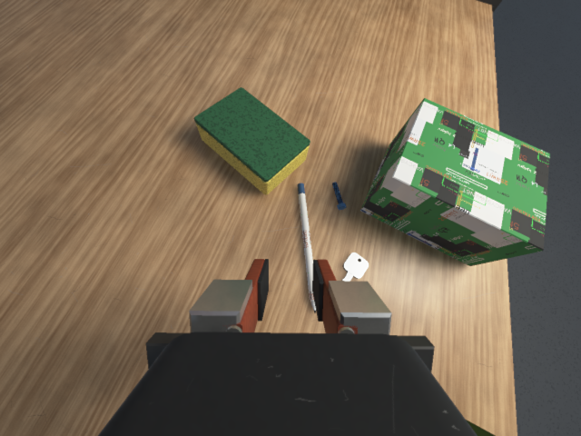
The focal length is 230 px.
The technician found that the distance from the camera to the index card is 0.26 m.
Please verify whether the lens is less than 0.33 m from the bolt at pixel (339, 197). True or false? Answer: True.
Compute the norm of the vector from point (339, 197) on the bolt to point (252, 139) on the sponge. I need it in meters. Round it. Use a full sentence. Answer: The 3D distance between point (339, 197) on the bolt and point (252, 139) on the sponge comes to 0.12 m.
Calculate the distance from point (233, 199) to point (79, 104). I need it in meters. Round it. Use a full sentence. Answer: The segment joining point (233, 199) and point (79, 104) has a length of 0.23 m.
